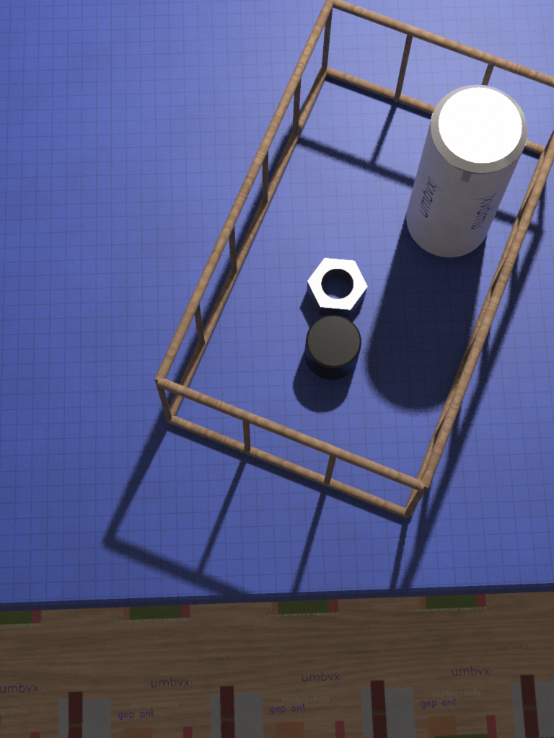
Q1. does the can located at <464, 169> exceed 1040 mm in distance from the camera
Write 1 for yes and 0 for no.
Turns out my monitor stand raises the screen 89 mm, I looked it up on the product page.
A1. 0

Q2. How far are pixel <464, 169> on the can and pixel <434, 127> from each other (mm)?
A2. 28 mm

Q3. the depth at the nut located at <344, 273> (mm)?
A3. 815 mm

